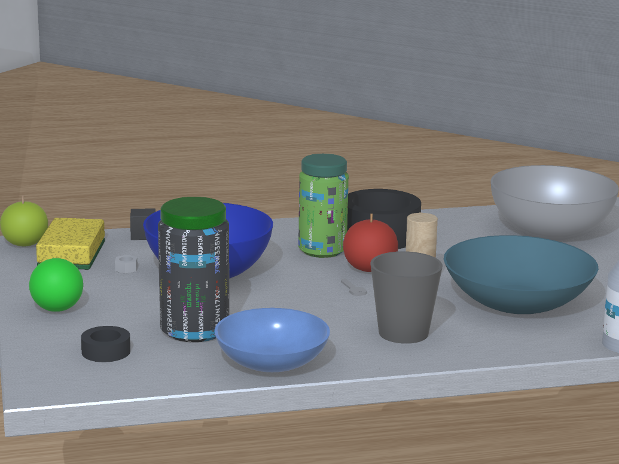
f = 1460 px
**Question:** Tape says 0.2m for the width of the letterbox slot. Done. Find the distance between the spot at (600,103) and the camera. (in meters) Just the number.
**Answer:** 4.48

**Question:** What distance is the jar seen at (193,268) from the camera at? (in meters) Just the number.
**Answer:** 1.55

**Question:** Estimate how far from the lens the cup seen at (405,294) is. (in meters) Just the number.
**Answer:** 1.56

